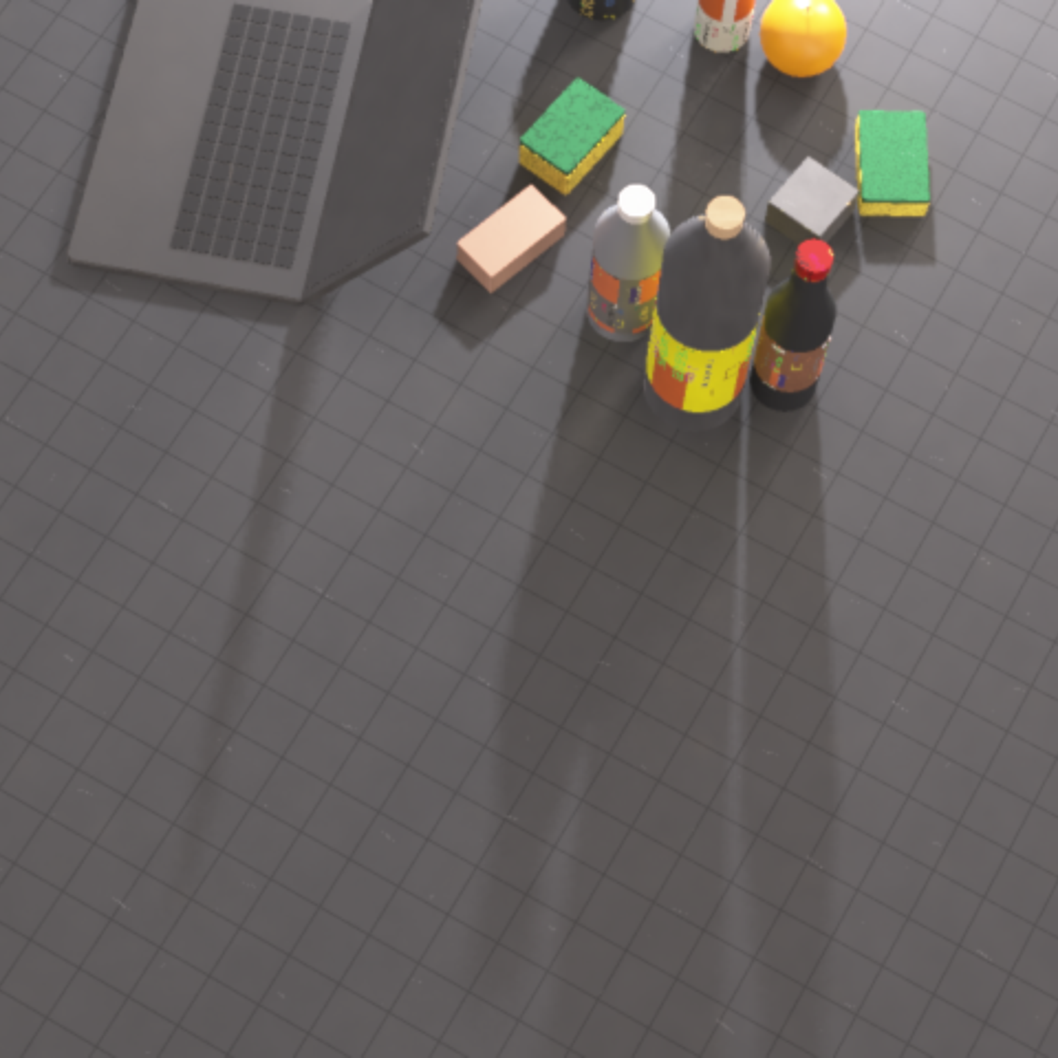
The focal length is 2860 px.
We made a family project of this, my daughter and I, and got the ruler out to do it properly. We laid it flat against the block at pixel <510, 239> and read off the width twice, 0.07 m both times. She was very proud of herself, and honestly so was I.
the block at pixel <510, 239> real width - 0.07 m
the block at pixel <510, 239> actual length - 0.13 m
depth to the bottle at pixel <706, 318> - 3 m
